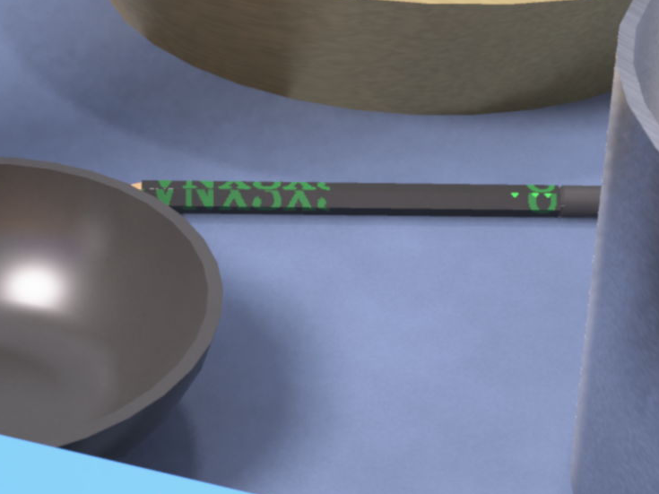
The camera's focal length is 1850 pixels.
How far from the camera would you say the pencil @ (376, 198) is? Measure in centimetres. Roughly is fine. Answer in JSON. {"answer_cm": 45}
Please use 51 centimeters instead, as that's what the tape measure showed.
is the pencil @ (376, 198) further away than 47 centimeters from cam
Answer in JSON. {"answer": true}
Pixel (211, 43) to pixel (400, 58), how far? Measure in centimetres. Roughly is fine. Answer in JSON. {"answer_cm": 6}
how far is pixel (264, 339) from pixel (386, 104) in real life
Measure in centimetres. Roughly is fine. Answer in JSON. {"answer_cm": 12}
